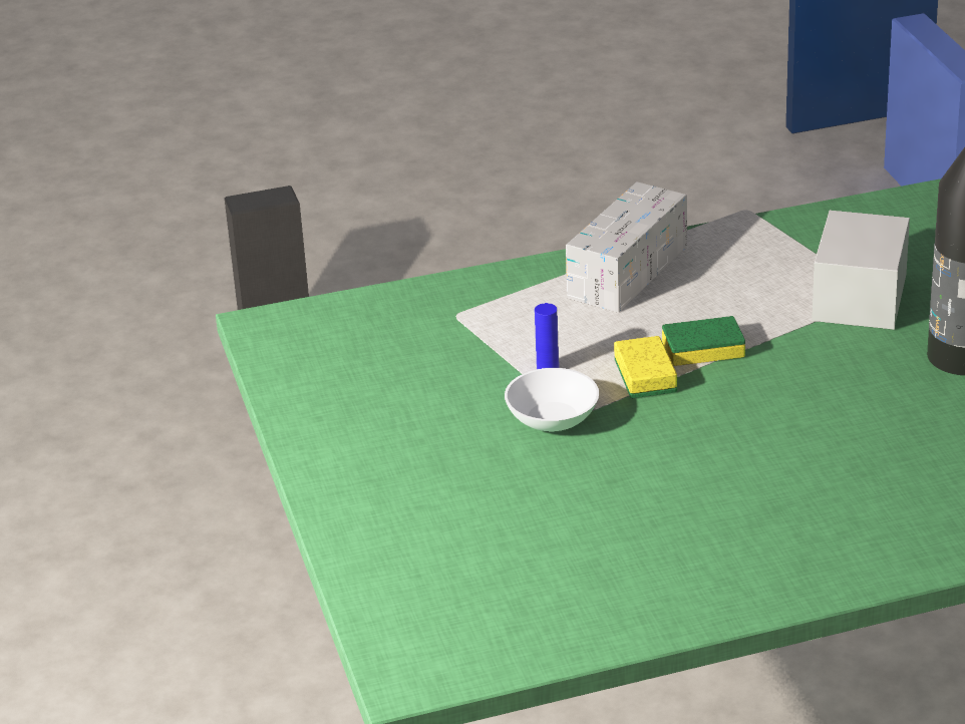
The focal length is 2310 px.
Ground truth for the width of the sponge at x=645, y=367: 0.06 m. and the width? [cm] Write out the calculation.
Real size = 6.0 cm (as stated)
Answer: 6.0 cm
